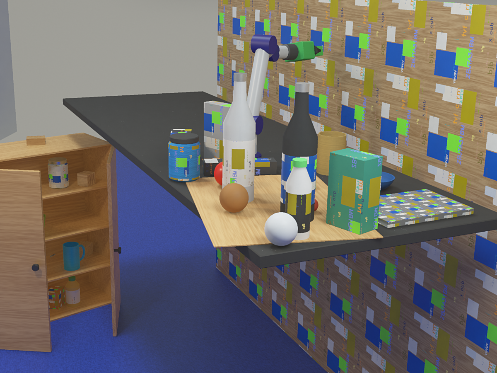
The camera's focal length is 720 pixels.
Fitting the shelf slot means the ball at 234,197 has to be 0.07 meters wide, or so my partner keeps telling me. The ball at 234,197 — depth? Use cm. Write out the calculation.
Physical span ≈ 6.5 cm
Edge pixels: (219, 197), (248, 197)
Span in the image = 248 - 219 = 29 px
Distance = focal length * physical span / span in the image = 720 * 6.5 / 29 = 161.4 cm
